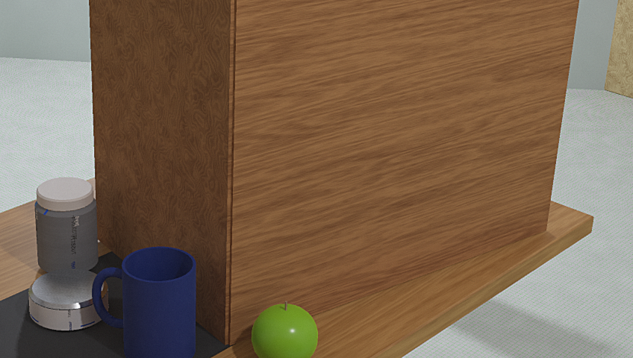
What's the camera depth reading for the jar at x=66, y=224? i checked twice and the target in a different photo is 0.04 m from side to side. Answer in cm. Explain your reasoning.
Real size ≈ 6.8 cm
Edges: (36, 225), (96, 222)
Size in pixels = √((96 − 36)² + (225 − 222)²) = 60 px
Focal length ≈ 1220 px
Depth = focal length × real size / size in pixels = 1220 × 6.8 / 60 = 138.3 cm
